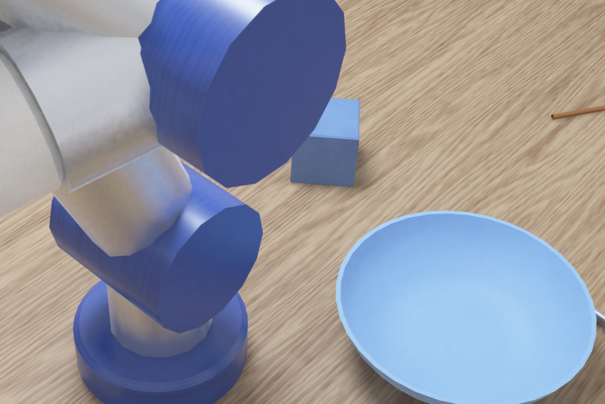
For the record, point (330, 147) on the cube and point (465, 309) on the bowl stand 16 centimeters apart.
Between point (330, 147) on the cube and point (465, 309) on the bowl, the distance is 16 centimeters.
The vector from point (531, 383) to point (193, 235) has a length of 25 centimeters.
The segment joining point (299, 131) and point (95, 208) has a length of 14.2 centimeters.
